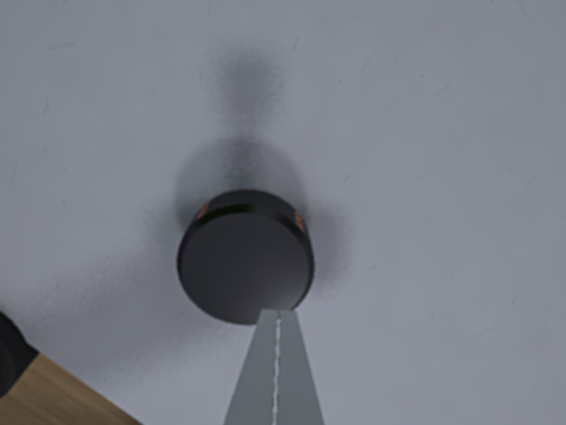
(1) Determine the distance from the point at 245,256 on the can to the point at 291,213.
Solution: Approximately 0.038 meters.
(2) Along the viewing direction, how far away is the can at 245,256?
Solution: Approximately 0.226 meters.
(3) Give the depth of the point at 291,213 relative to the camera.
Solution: Approximately 0.233 meters.
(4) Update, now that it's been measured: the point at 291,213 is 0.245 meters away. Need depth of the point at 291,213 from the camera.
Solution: 0.245 meters.
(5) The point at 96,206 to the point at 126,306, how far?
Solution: Approximately 0.084 meters.
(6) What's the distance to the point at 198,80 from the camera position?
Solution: Approximately 0.234 meters.
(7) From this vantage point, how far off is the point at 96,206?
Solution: Approximately 0.263 meters.
